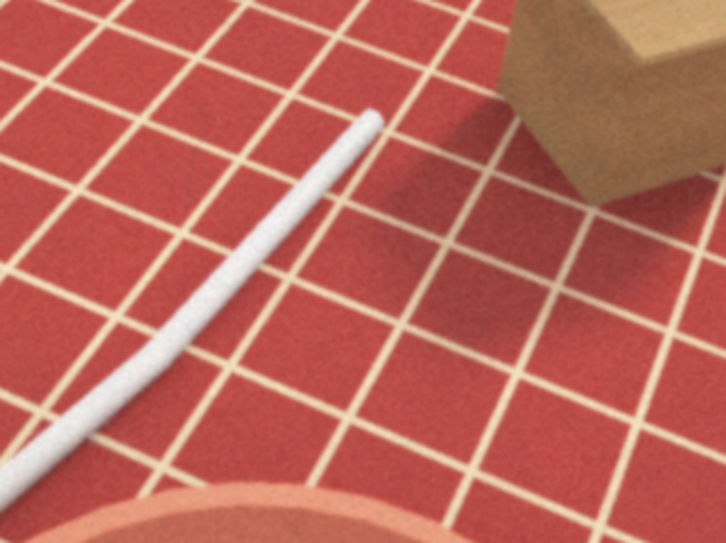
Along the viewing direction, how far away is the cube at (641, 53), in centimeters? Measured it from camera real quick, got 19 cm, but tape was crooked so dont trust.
18.4

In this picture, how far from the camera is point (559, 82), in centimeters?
20.5

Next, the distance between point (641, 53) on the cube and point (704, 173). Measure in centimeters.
4.2

